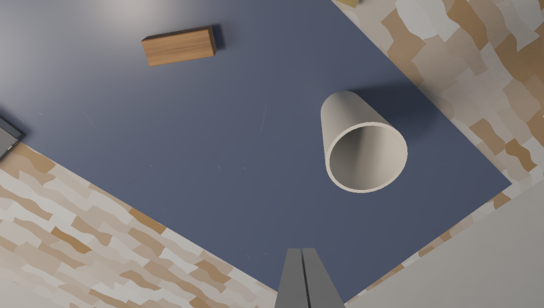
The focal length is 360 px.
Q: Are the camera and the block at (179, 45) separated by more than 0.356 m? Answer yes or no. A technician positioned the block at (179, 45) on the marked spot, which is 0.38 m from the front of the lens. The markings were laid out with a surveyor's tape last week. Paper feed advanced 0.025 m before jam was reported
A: yes
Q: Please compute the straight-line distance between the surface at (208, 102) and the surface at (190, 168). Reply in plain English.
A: The segment joining the surface at (208, 102) and the surface at (190, 168) has a length of 0.099 m.
